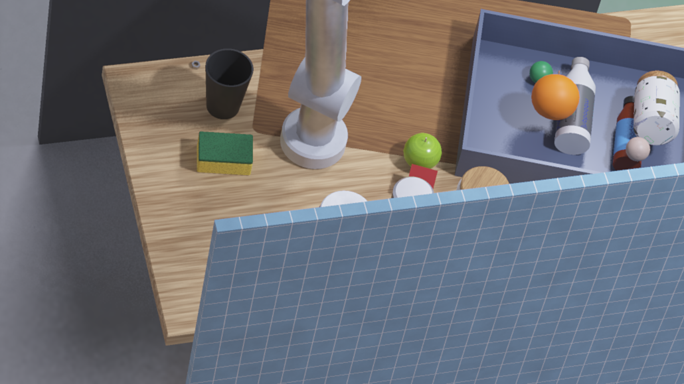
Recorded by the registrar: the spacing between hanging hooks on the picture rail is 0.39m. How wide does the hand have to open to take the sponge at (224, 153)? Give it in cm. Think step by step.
Depth ≈ 456.2 cm
Edges: (197, 151), (252, 155)
Size in the image = √((252 - 197)² + (155 - 151)²) = 55 px
Focal length ≈ 2840 px
Real size = depth × size in the image / focal length = 456.2 × 55 / 2840 = 8.8 cm
